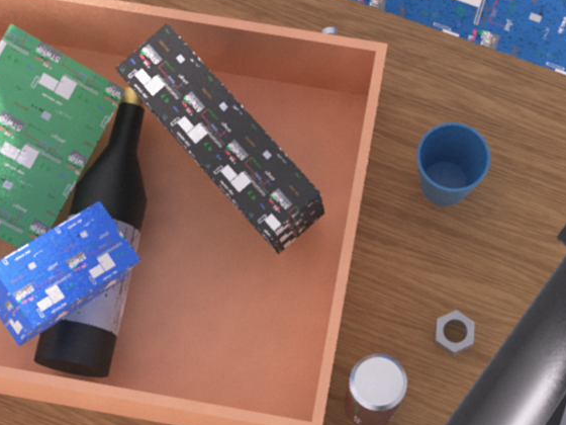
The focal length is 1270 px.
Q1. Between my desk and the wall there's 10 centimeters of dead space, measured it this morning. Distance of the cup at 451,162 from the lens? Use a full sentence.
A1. In camera coordinates, the cup at 451,162 has a depth of 137 centimeters.

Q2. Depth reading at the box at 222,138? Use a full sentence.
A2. The z-distance from the camera to the box at 222,138 is 118 centimeters.

